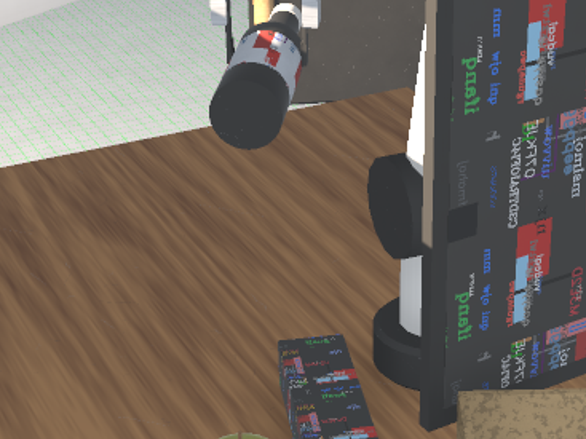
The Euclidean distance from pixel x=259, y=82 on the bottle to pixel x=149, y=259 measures 176 mm.
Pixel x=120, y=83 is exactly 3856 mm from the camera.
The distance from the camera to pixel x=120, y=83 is 3856 mm.
